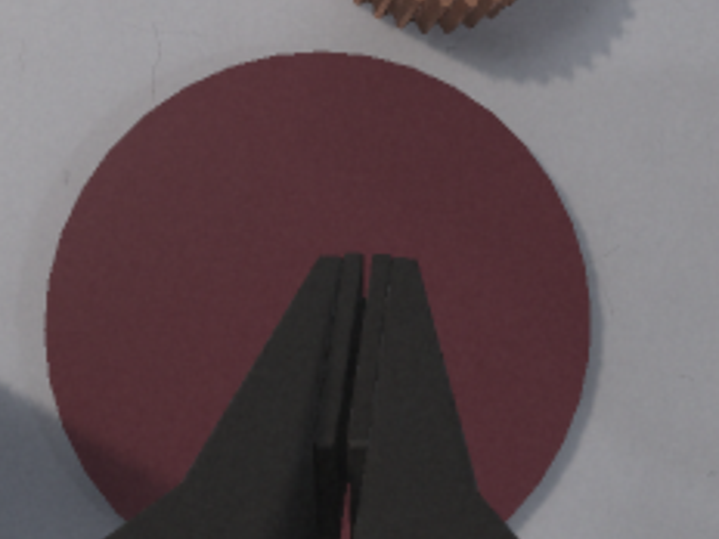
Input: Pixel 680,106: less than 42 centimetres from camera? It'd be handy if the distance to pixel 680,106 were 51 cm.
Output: Yes
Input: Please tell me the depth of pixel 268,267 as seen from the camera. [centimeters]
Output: ~22.6 centimetres
